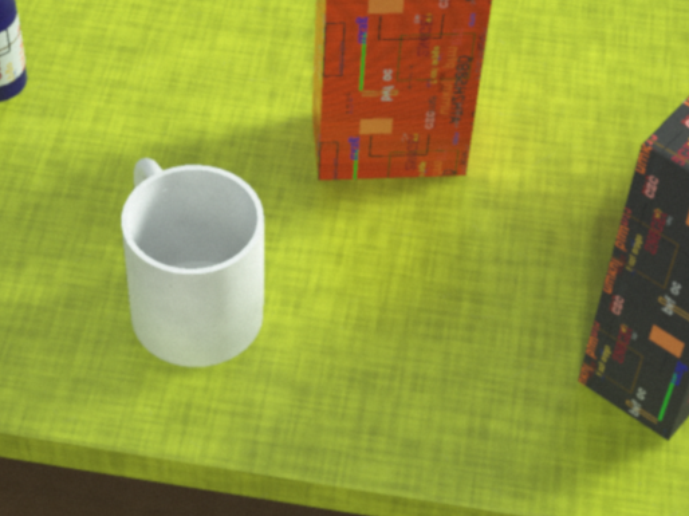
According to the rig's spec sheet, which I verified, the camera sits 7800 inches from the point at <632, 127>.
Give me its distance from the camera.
That 7800 inches doesn't fit this picture. I'd estimate 42.5 inches.
